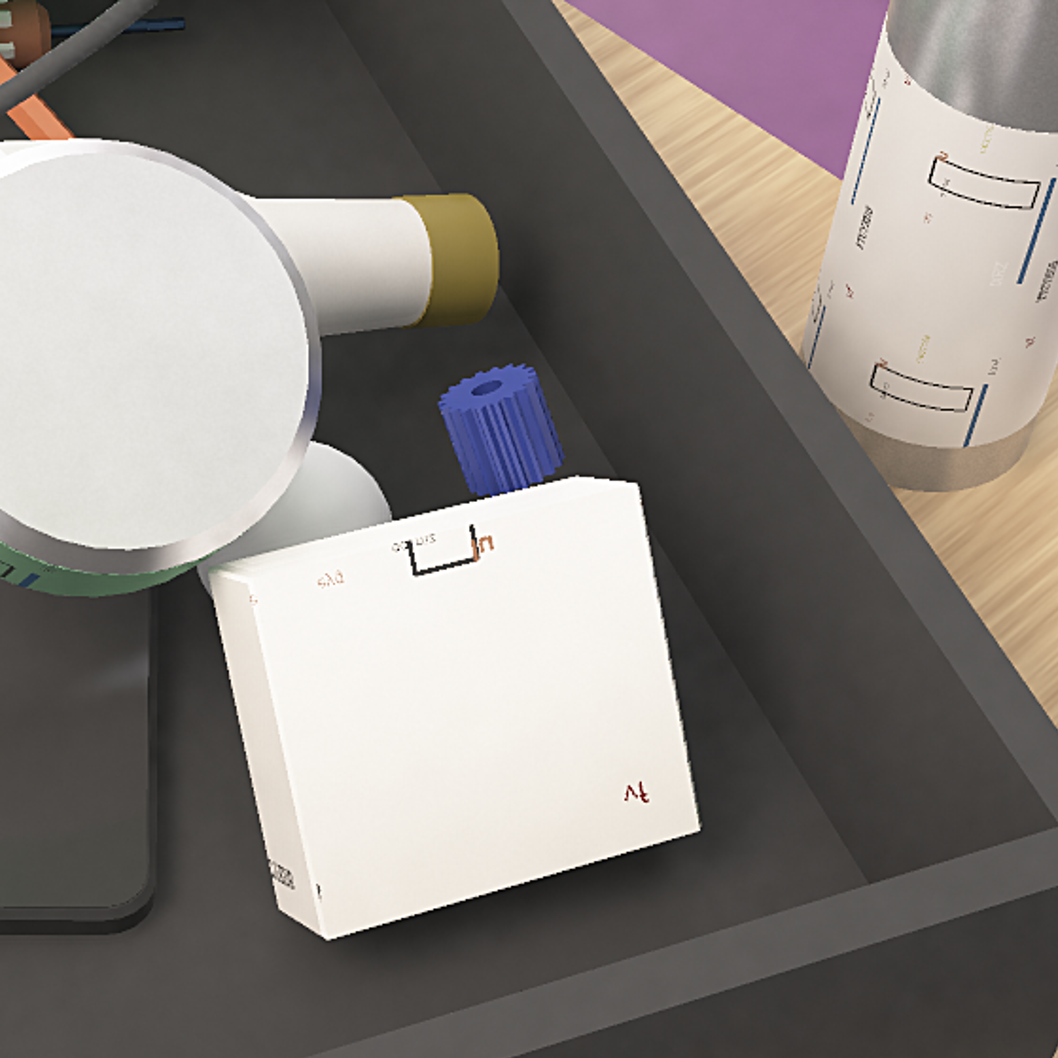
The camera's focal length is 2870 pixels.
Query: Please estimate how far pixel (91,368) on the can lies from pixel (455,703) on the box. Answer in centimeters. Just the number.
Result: 9.4
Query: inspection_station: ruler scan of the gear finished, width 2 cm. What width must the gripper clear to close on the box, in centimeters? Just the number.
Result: 8.4
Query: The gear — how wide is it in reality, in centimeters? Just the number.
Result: 2
